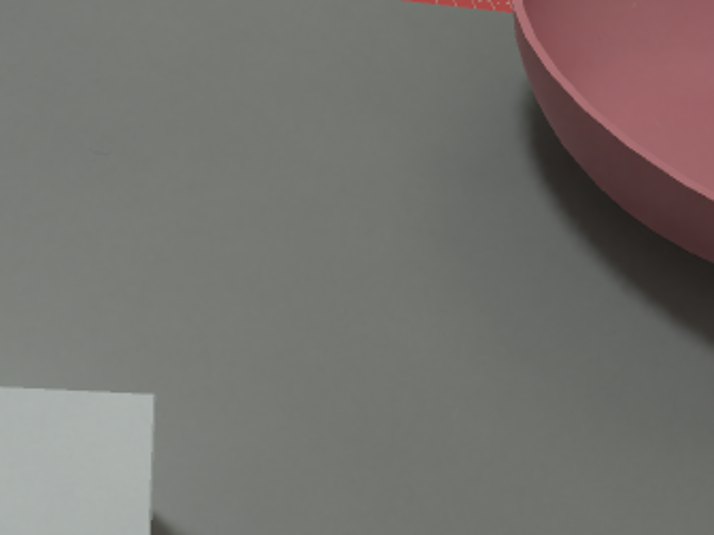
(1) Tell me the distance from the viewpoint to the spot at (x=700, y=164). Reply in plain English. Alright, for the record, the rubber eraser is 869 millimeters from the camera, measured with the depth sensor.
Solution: The camera is 281 millimeters from the spot at (x=700, y=164).
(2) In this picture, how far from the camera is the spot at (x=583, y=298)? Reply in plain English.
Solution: 233 millimeters from the camera.
